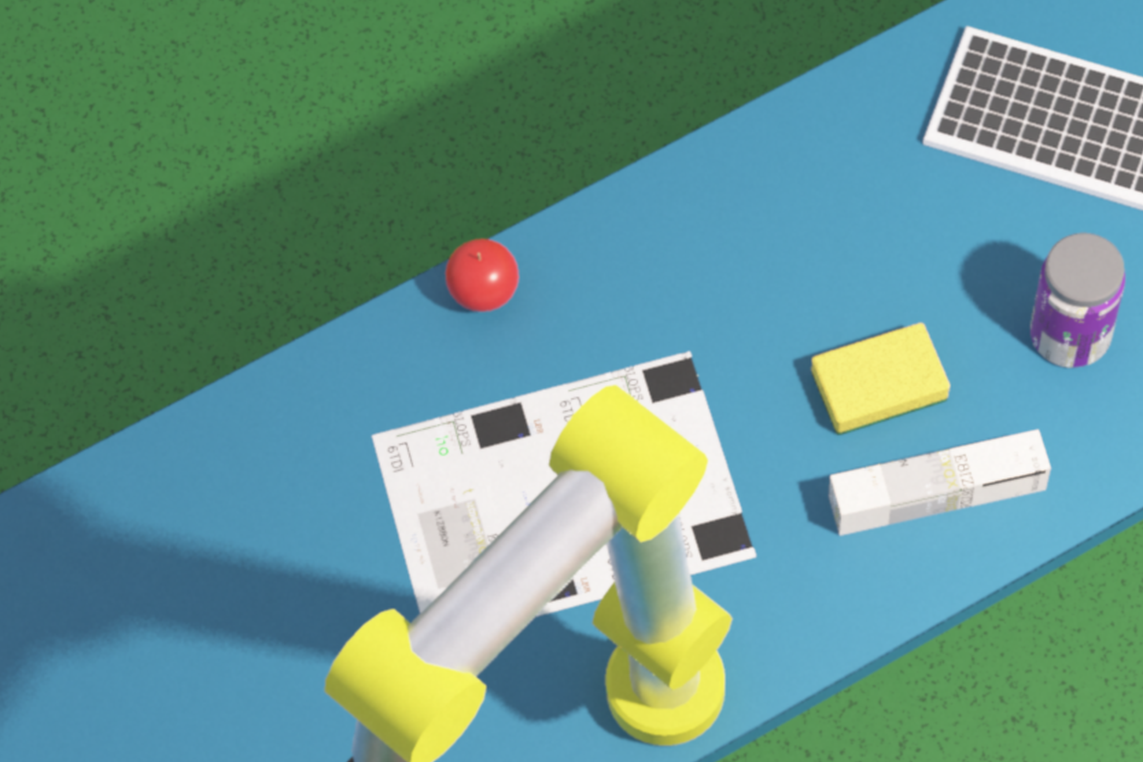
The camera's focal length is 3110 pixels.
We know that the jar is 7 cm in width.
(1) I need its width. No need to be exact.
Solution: 7 cm
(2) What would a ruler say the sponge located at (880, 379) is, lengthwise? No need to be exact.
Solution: 11 cm
